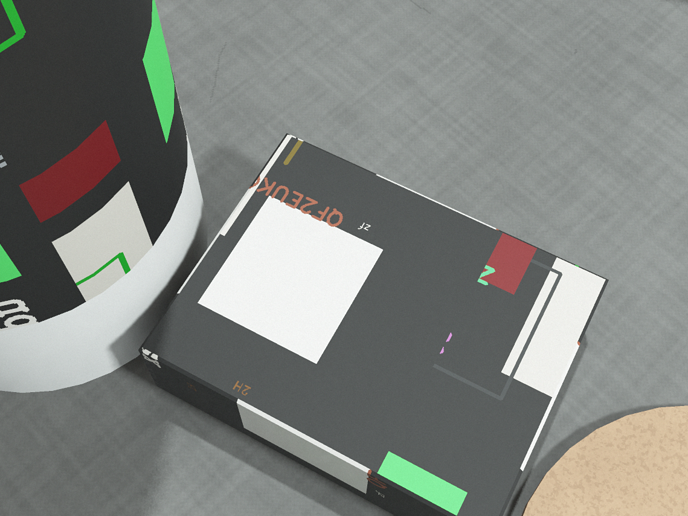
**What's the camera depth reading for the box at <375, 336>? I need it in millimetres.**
213 millimetres

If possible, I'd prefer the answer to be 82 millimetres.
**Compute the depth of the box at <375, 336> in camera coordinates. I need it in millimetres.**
213 millimetres

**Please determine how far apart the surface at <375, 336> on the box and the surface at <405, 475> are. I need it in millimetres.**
33 millimetres

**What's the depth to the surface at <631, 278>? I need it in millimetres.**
251 millimetres

